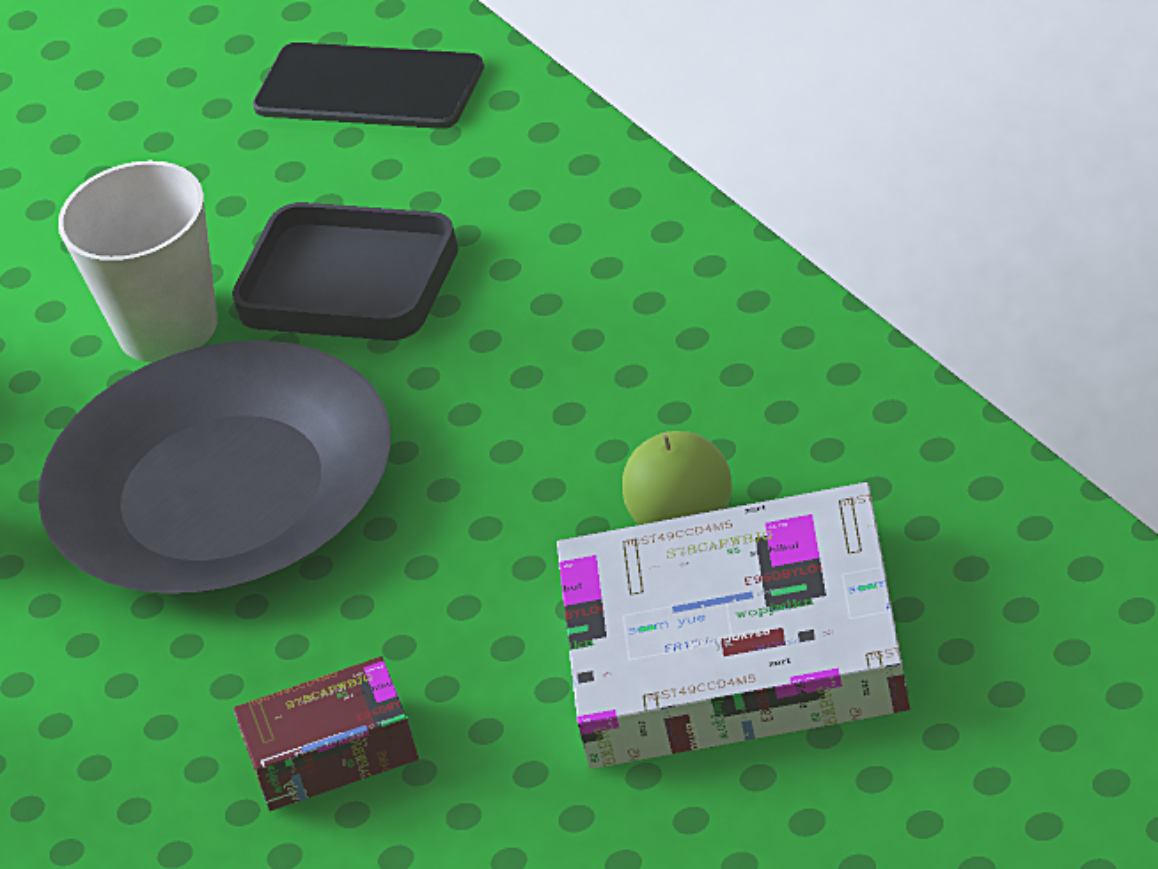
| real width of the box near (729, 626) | 0.18 m |
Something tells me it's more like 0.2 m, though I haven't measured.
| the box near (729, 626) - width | 0.18 m |
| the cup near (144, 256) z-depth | 3.05 m |
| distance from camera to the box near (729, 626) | 2.81 m |
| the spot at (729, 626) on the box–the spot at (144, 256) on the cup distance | 0.47 m |
